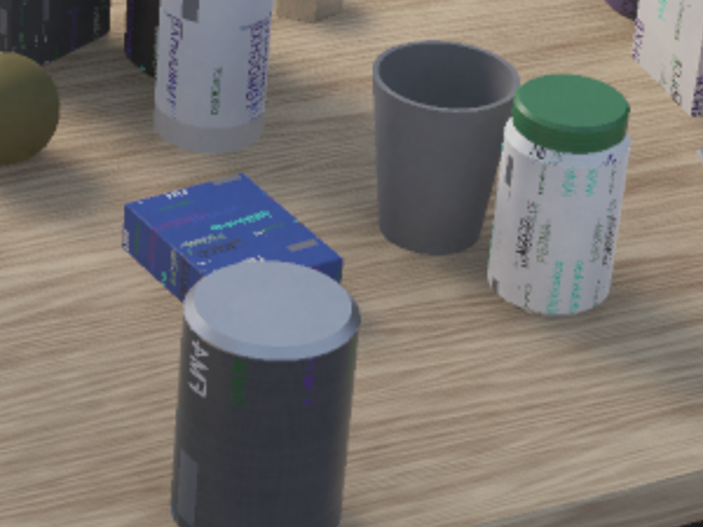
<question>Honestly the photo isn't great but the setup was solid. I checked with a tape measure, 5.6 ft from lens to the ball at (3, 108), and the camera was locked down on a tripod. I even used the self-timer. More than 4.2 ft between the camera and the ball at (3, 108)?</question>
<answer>yes</answer>
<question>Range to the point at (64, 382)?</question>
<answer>5.2 ft</answer>
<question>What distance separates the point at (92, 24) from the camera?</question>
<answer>6.1 ft</answer>
